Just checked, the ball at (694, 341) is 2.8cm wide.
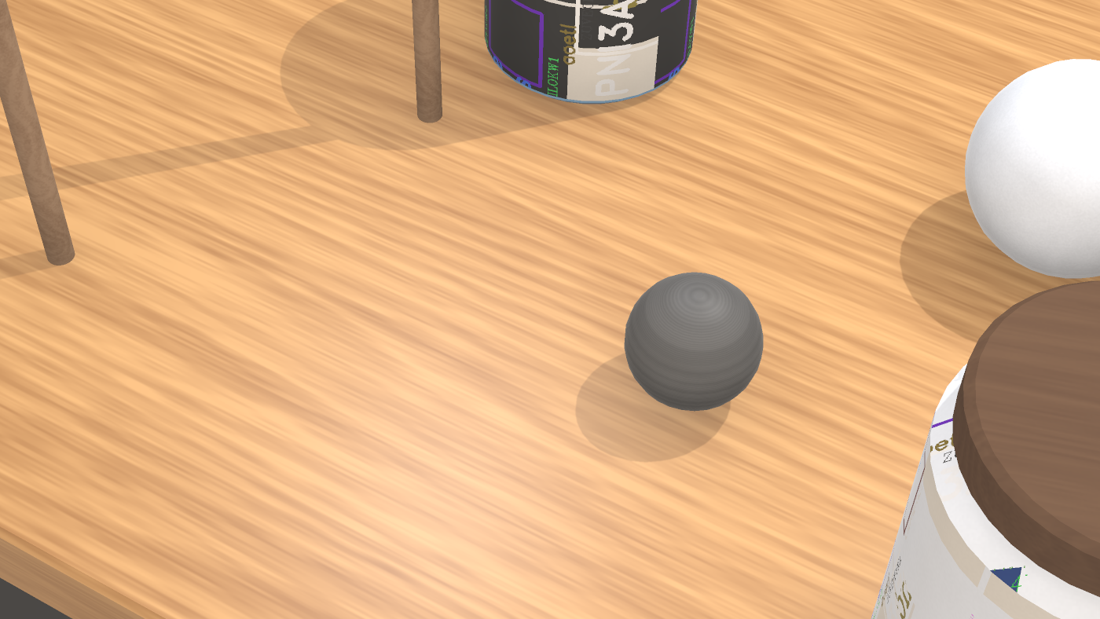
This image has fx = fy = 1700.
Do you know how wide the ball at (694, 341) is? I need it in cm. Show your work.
Real span = 2.8 cm (given)
Answer: 2.8 cm
